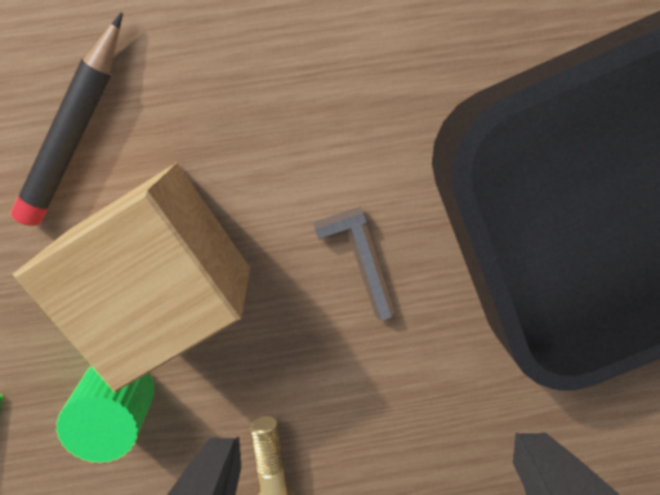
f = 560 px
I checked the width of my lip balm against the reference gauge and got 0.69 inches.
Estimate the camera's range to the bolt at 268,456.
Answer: The camera is 9.9 inches from the bolt at 268,456.
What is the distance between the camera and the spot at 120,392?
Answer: About 8.8 inches.
